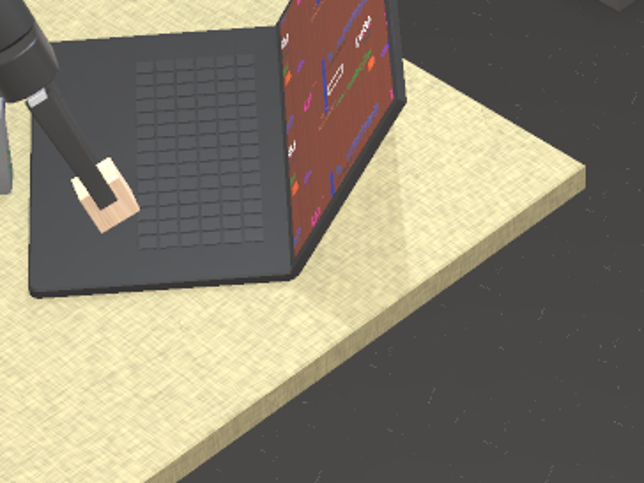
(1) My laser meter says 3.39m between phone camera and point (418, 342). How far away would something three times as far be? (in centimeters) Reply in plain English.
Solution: It works out to 1017 centimeters.
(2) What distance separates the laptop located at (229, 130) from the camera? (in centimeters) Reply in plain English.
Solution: The depth of the laptop located at (229, 130) is 273 centimeters.
